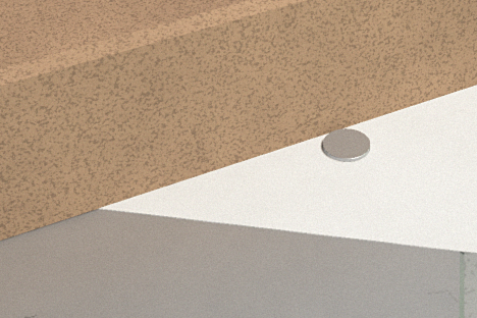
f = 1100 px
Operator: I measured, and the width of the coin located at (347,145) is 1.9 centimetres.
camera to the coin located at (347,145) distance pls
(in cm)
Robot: 44.7 centimetres
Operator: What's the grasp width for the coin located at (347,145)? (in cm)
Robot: 1.9 centimetres
